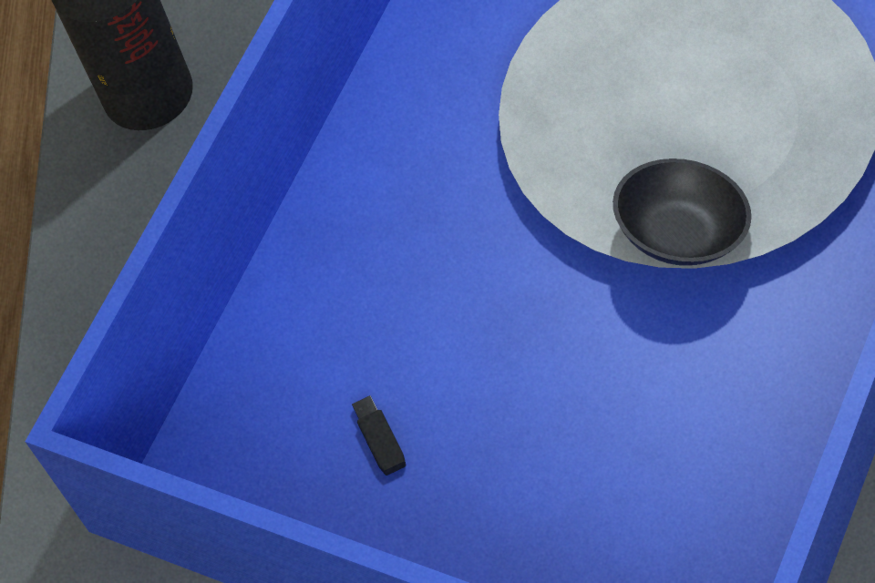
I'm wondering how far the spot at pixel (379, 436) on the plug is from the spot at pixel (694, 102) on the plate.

0.29 meters

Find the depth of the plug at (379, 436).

1.2 meters

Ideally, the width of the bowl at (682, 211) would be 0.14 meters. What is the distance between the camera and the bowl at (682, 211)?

1.24 meters

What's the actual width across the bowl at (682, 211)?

0.08 meters

